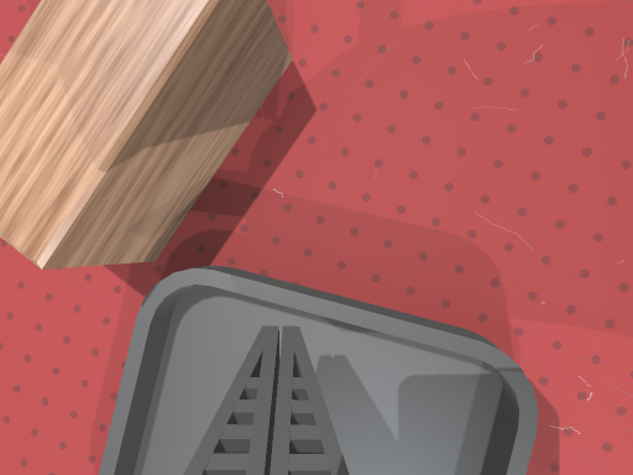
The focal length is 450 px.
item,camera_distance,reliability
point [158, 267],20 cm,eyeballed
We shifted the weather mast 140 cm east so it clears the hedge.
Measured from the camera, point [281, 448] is 8 cm away.
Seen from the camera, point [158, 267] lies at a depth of 17 cm.
